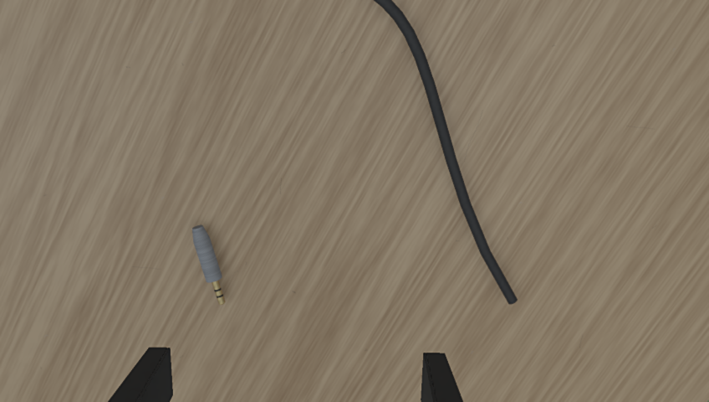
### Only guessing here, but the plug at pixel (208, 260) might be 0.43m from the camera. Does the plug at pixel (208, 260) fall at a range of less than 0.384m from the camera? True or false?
True.

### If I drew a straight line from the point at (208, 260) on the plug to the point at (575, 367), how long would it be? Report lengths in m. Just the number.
0.203

